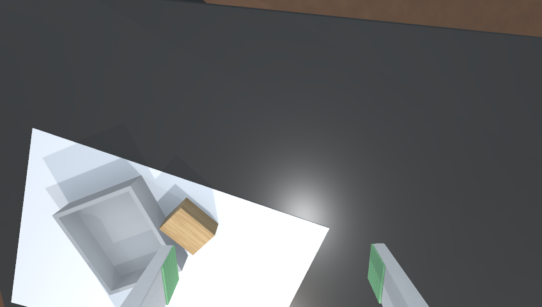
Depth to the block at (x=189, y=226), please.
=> Looks like 38 cm.
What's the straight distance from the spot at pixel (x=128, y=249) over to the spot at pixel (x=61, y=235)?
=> Somewhere around 9.7 cm.
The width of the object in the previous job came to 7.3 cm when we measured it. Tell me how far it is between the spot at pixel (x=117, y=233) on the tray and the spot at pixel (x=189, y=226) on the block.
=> About 11.7 cm apart.
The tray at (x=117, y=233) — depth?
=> 41.3 cm, roughly.
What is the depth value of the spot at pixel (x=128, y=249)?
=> 42.2 cm or so.
